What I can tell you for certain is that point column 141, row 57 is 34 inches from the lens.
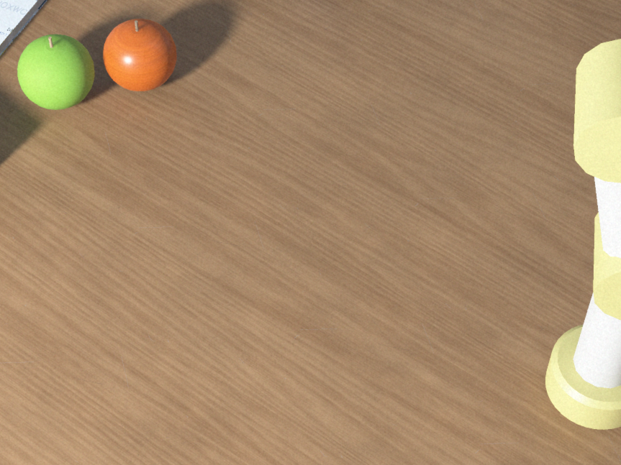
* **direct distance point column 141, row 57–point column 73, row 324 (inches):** 7
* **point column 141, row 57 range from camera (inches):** 34
